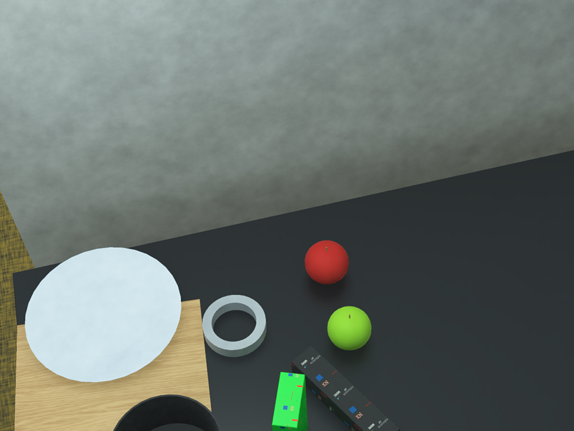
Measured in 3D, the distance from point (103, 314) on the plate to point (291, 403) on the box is 0.45m.
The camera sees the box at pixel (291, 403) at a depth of 1.37m.
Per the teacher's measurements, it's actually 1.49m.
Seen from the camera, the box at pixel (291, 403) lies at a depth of 1.49m.
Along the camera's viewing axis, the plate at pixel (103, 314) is 1.82m out.
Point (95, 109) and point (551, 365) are 0.99m apart.
